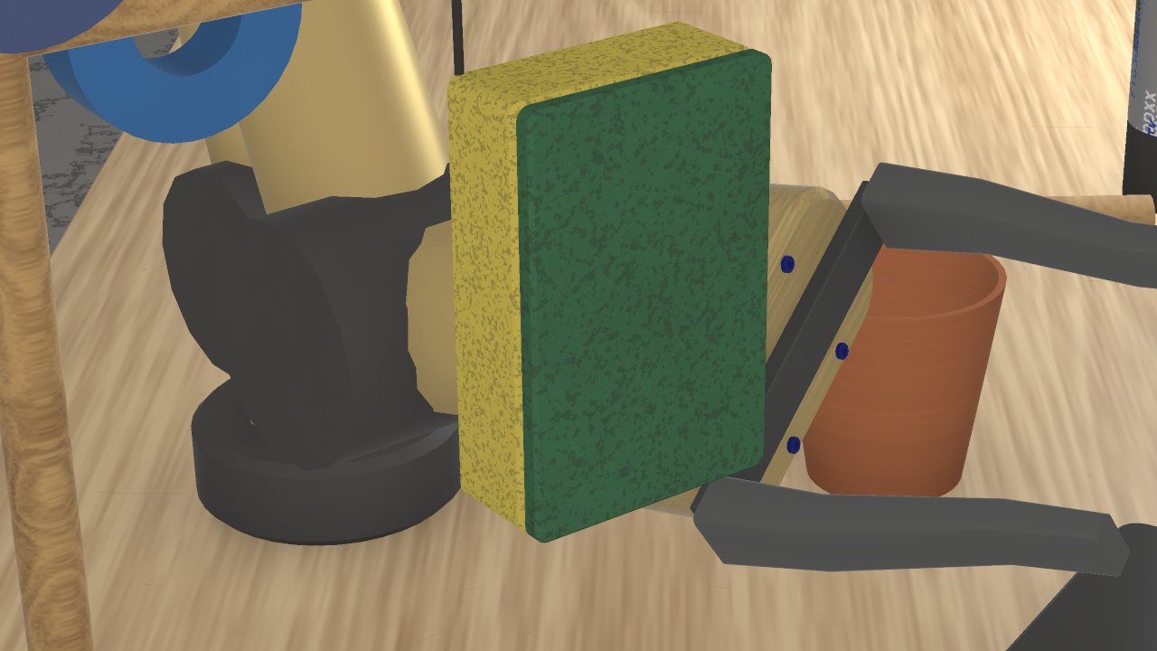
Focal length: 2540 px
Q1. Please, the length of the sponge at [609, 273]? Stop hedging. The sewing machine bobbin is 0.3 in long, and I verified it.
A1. 4.4 in.

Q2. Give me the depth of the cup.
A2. It's about 37.8 in away.

